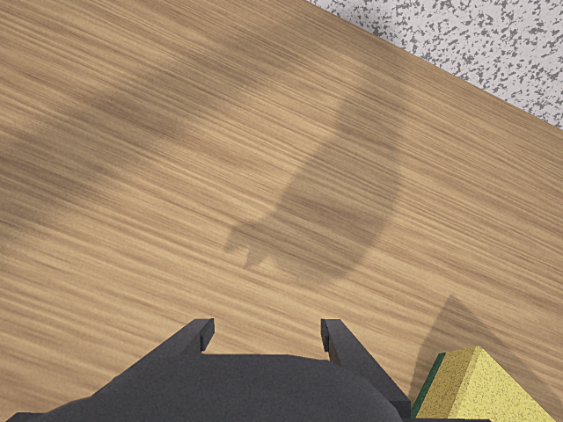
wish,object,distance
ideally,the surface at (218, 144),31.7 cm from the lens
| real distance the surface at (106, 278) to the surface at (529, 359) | 29.7 cm |
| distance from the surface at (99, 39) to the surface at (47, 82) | 7.7 cm |
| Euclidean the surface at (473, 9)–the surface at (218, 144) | 47.8 cm |
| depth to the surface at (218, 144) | 23.4 cm |
